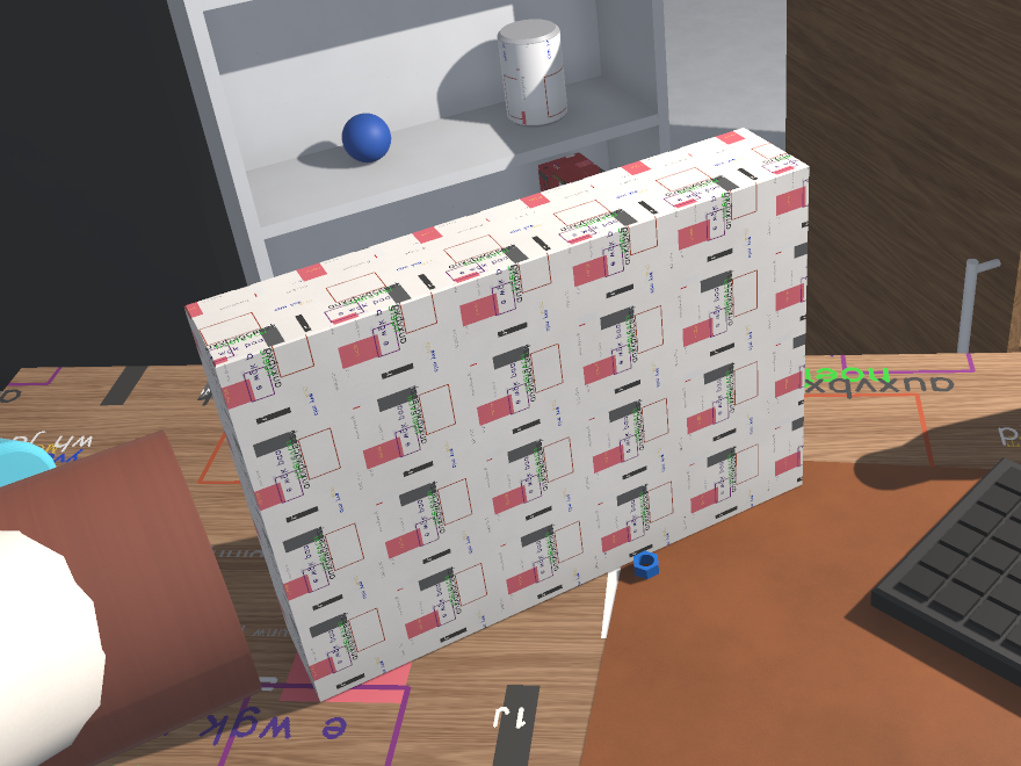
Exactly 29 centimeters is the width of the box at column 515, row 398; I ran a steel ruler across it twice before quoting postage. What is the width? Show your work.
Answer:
True size = 29.0 cm (given)
There's nothing to calculate: the width is 29.0 cm.
